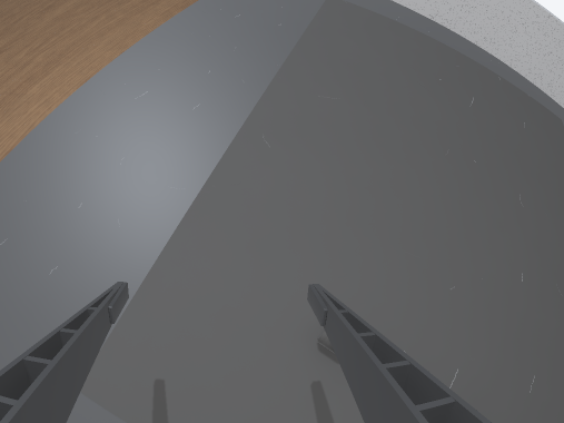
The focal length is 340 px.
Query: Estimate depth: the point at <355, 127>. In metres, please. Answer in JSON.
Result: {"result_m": 0.263}
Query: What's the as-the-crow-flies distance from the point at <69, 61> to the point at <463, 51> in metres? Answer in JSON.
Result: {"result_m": 1.899}
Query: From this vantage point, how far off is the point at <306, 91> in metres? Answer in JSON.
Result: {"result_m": 0.274}
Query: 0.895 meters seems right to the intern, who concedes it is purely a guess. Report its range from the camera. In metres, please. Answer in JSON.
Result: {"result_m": 0.274}
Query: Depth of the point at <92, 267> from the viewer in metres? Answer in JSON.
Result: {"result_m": 0.172}
